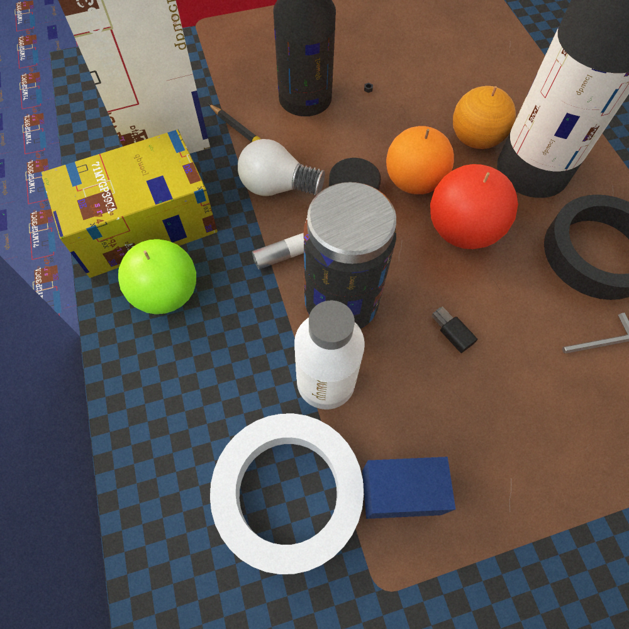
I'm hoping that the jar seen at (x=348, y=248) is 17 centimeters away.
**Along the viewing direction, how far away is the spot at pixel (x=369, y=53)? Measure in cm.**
62.8 centimeters

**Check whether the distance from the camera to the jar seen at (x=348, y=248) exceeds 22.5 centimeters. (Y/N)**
Y

